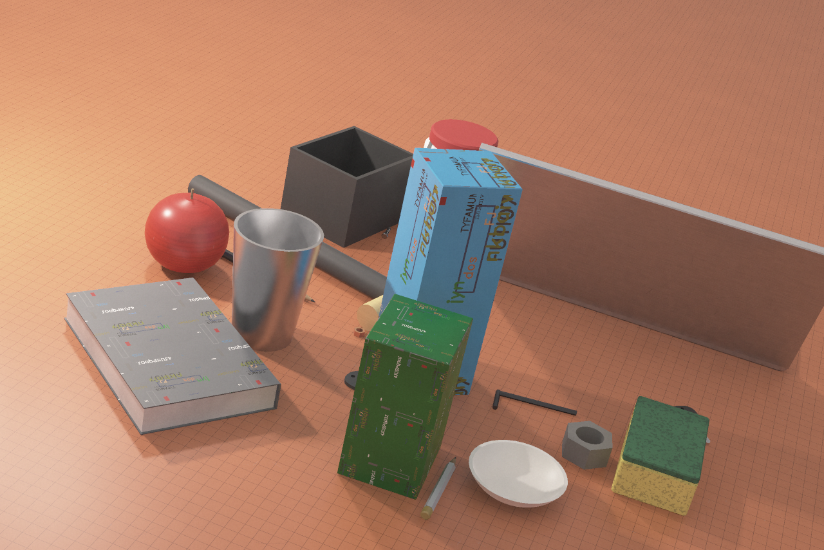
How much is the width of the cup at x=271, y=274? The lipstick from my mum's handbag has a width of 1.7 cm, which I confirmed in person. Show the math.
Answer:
Depth ≈ 113.0 cm
Endpoints: (232, 278), (310, 281)
Span in the image = √((310 − 232)² + (281 − 278)²) = 78 px
Focal length ≈ 1310 px
Actual span = depth × span in the image / focal length = 113.0 × 78 / 1310 = 6.7 cm
